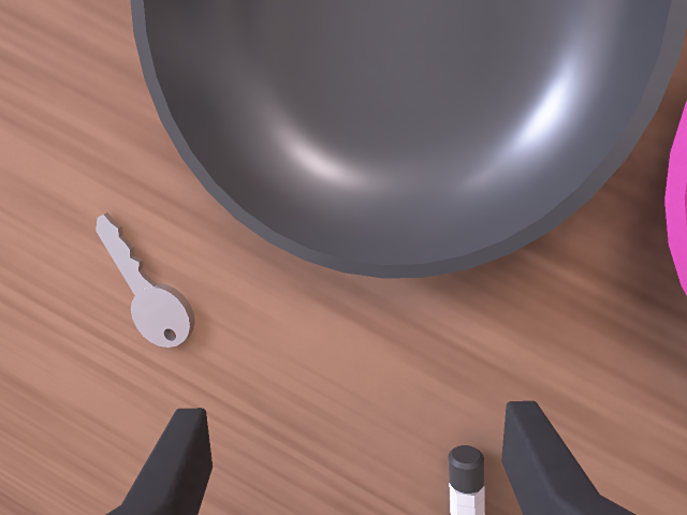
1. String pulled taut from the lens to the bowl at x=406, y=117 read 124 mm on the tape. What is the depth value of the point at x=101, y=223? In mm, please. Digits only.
159
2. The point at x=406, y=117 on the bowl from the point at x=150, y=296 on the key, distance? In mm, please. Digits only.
89
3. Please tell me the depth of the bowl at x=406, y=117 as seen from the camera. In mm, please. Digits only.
124
